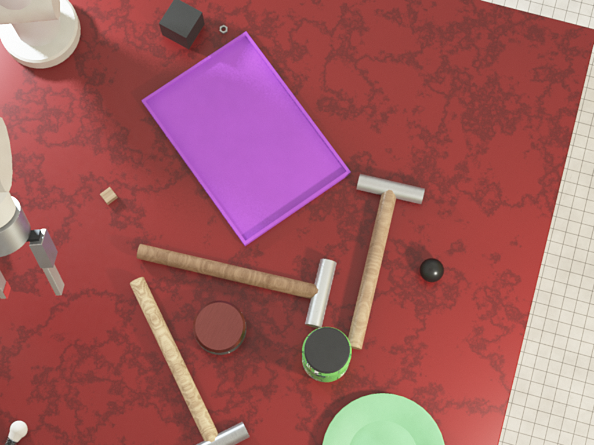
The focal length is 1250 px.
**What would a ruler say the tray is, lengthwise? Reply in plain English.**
My estimate is 31 centimeters.

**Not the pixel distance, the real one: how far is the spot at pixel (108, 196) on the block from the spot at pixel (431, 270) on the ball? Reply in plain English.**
roughly 55 centimeters

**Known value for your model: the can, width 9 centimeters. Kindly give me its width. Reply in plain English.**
It's 9 centimeters, as stated.

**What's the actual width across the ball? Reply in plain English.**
4 centimeters wide.

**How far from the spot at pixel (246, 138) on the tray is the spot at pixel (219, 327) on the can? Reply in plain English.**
It comes to 35 centimeters.

